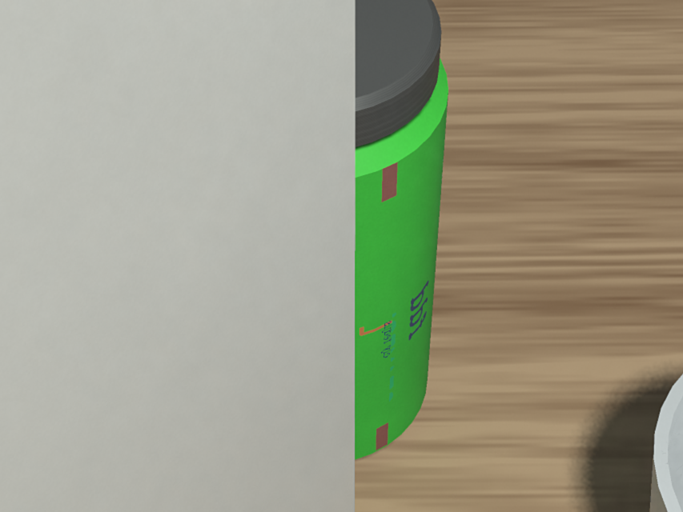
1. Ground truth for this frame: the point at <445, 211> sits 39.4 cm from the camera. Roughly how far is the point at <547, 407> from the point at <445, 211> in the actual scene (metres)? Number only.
0.072
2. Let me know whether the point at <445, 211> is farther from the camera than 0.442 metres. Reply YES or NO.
NO.
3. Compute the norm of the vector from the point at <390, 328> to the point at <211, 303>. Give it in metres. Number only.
0.1
